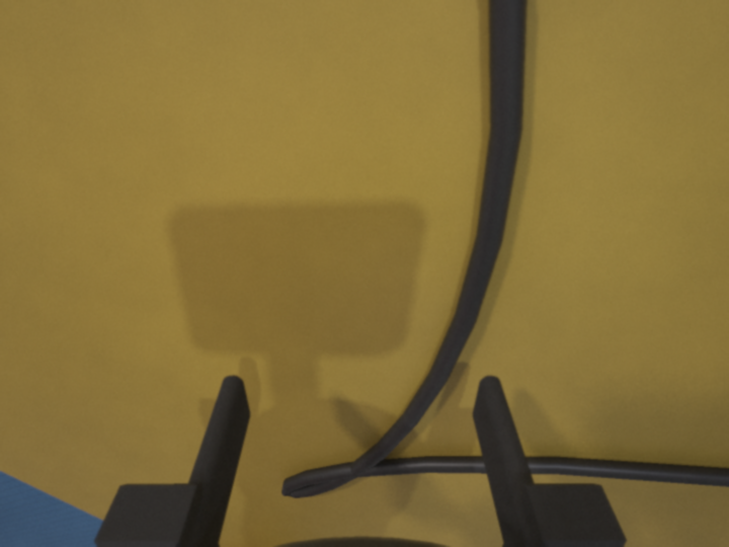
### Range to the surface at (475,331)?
142 mm or so.

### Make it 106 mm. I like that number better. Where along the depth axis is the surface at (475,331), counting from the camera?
Roughly 142 mm from the viewpoint.

